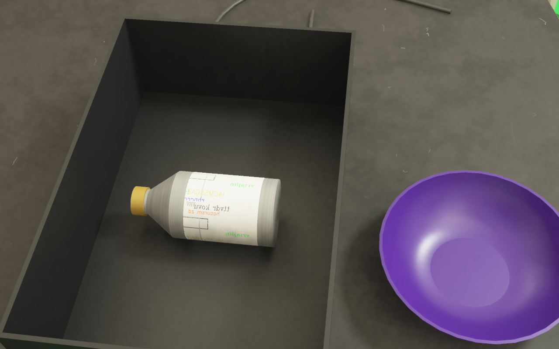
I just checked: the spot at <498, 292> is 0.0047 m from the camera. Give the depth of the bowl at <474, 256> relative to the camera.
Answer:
roughly 0.68 m
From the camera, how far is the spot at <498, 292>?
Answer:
Roughly 0.66 m. The 0.0047 m figure must have the wrong number or unit.
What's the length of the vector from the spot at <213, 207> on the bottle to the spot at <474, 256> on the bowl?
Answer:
roughly 0.27 m
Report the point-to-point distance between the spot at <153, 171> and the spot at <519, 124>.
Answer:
roughly 0.43 m
